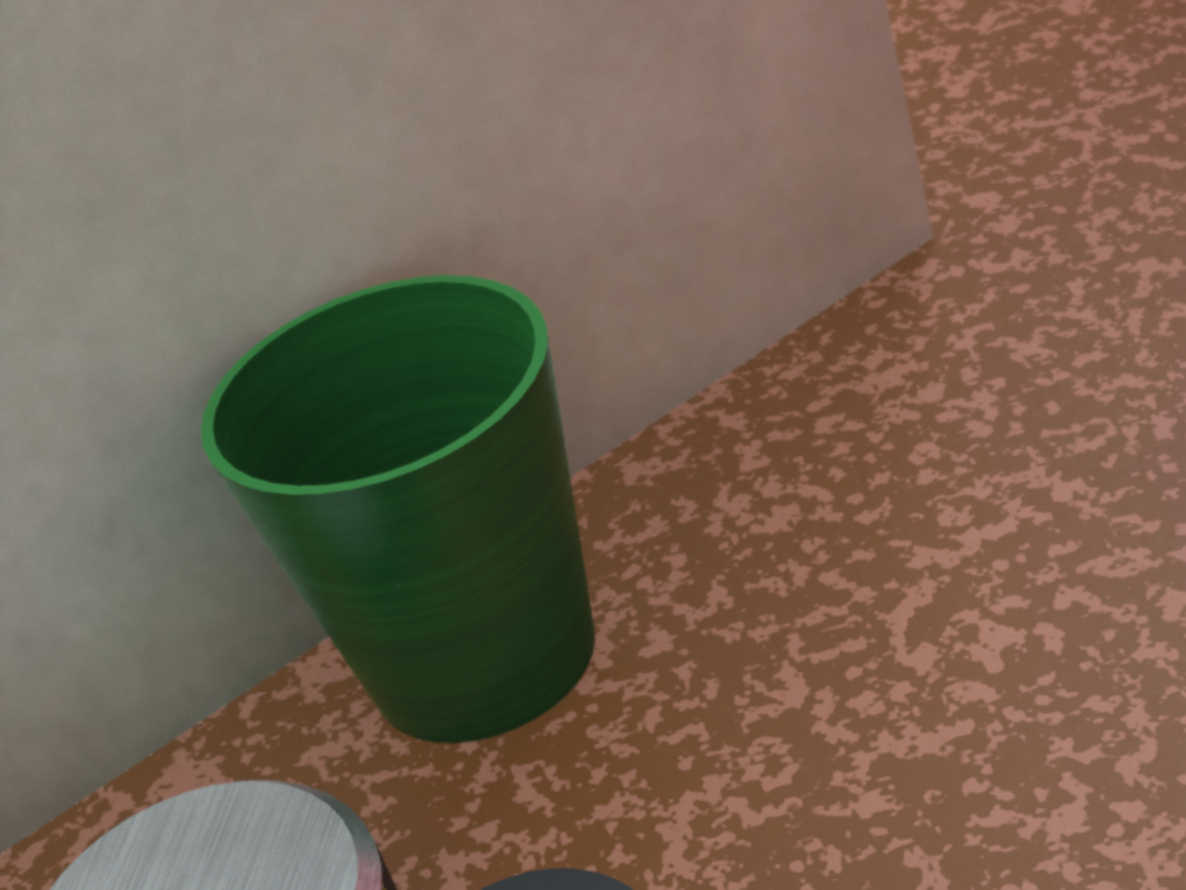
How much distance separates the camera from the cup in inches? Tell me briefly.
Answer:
Close to 19.3 in.
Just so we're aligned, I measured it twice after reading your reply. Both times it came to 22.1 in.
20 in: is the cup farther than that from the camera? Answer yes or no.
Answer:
yes
